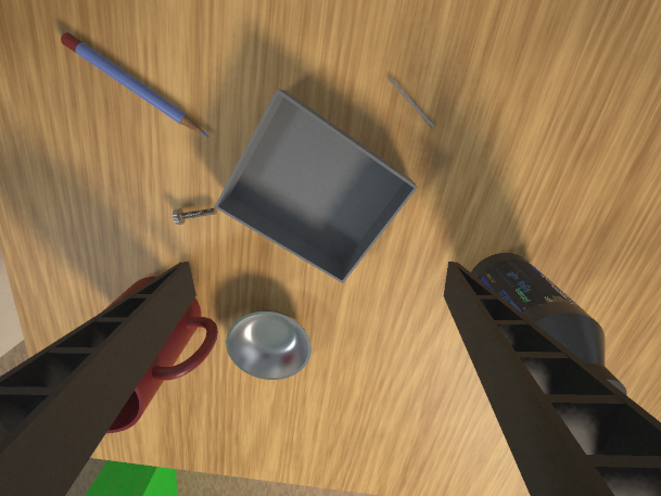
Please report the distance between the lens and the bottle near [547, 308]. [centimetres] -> 23.6 centimetres.
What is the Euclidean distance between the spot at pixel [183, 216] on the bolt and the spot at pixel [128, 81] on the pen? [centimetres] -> 11.1 centimetres.
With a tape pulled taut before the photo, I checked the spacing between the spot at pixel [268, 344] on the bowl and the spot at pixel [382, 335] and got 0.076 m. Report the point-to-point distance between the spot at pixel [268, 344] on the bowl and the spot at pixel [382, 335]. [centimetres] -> 7.6 centimetres.
